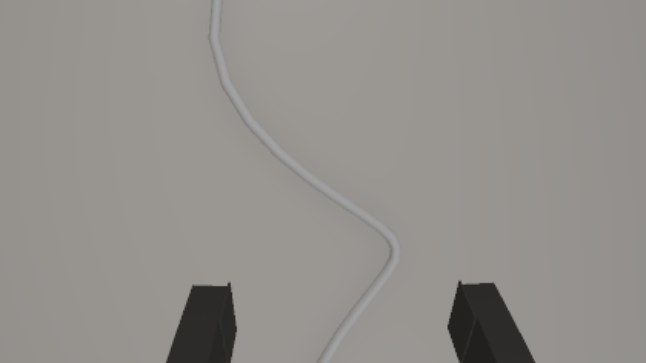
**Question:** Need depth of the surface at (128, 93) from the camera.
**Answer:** 0.162 m

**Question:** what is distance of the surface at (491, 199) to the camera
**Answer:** 0.19 m

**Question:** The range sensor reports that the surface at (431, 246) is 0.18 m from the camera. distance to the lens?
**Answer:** 0.18 m

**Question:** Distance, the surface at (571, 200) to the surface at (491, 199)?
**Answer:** 0.05 m

